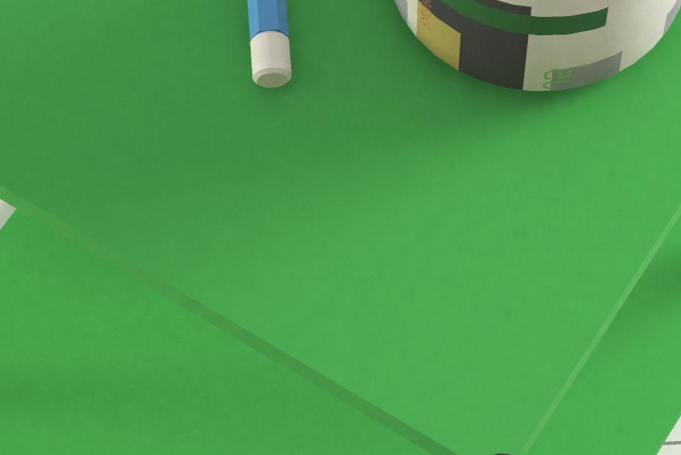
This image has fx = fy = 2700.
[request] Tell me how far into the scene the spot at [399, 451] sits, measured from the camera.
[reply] 94.2 centimetres
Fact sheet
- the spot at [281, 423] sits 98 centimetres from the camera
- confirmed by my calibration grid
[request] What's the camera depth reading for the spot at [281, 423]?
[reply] 98 centimetres
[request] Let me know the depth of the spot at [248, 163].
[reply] 72.1 centimetres
